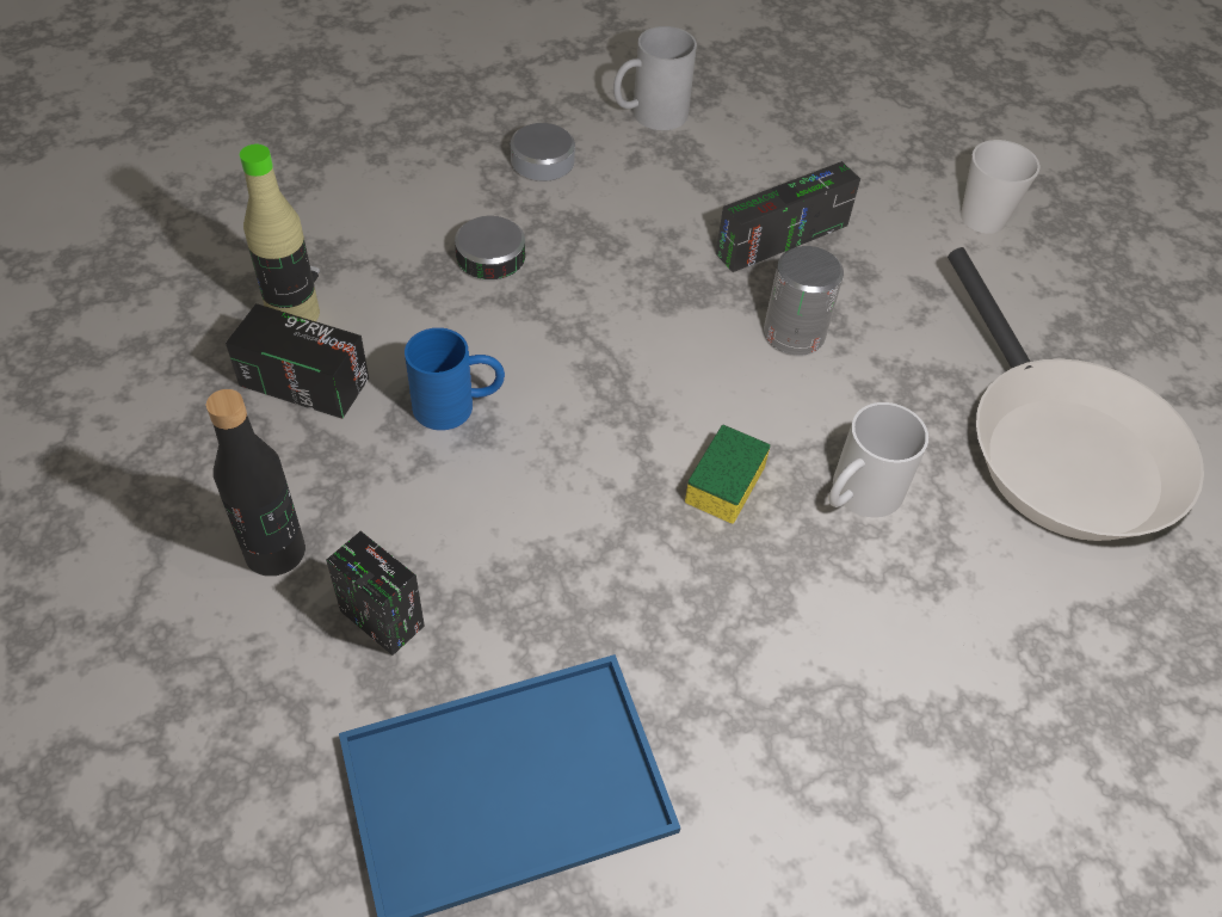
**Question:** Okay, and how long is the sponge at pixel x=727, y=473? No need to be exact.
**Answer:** roughly 0.1 m

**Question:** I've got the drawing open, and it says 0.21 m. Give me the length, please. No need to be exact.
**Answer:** 0.21 m

